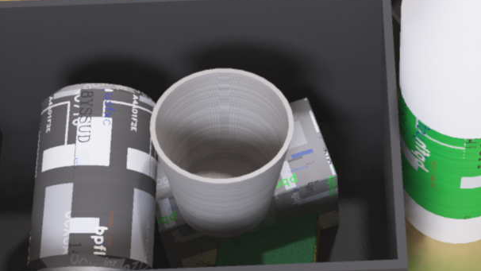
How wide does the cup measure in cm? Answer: 8.4 centimeters
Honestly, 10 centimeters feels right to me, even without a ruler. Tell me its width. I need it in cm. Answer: 8.4 centimeters
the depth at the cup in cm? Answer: 87.8 centimeters
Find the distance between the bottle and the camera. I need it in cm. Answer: 75.8 centimeters
